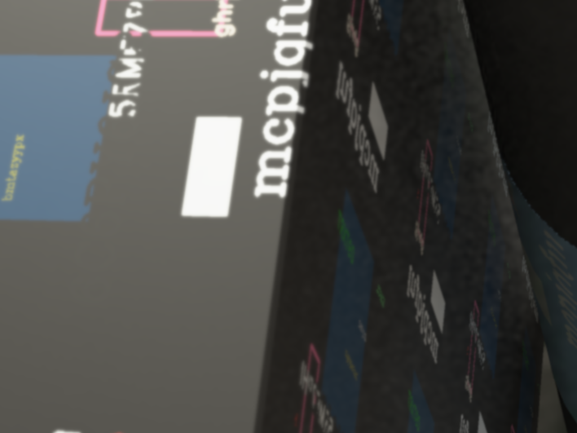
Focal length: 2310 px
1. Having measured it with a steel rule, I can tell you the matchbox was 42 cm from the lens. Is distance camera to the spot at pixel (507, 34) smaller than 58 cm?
yes
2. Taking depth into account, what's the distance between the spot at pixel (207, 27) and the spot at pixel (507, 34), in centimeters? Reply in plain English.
About 7 cm, straight-line.
